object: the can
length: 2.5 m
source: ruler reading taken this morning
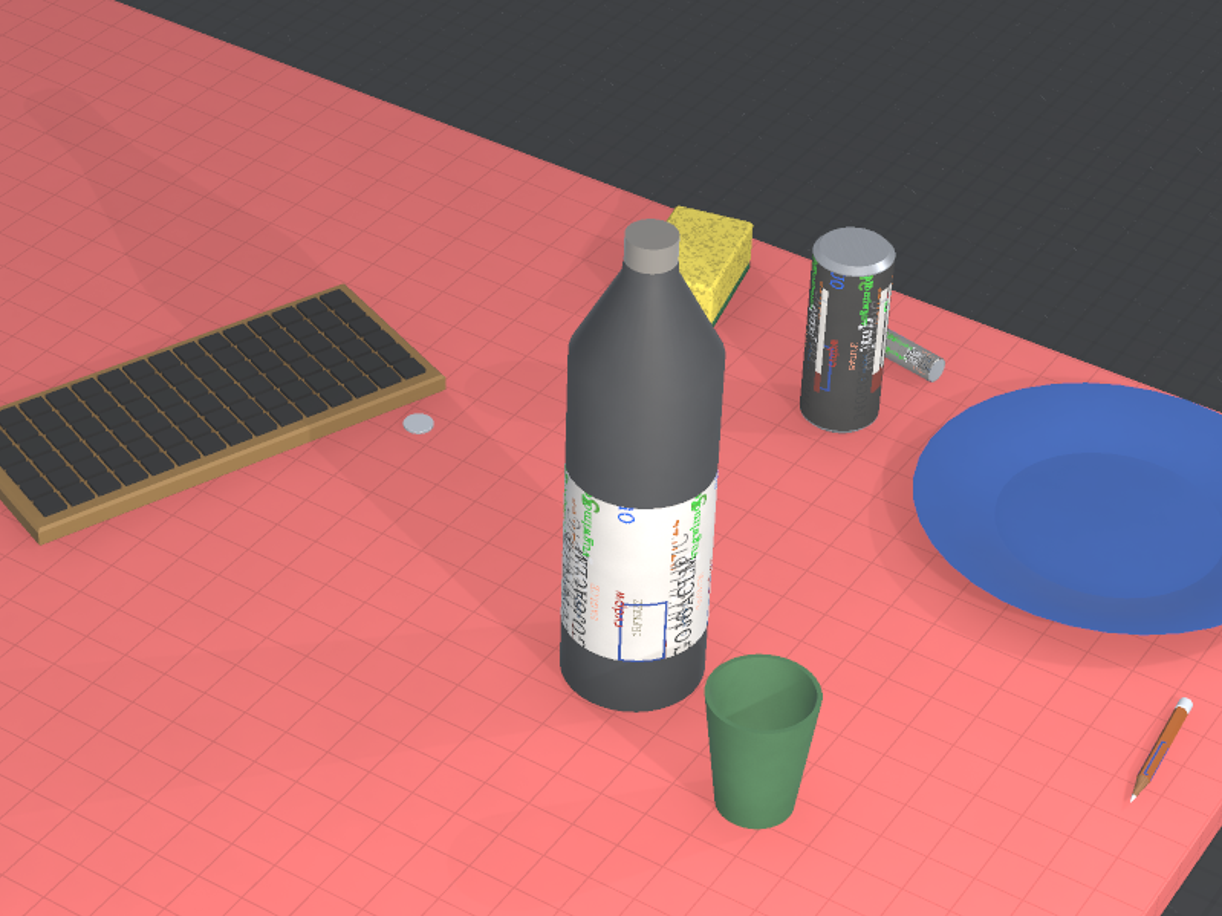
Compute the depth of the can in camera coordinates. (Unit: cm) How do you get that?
2.5 m can't be right, so I'll go by the picture.
Actual size ≈ 13.9 cm
Endpoints: (837, 432), (856, 228)
Size in pixels = √((856 − 837)² + (432 − 228)²) = 205 px
Focal length ≈ 3100 px
Distance from the camera = focal length × actual size ÷ size in pixels = 3100 × 13.9 ÷ 205 = 210.2 cm
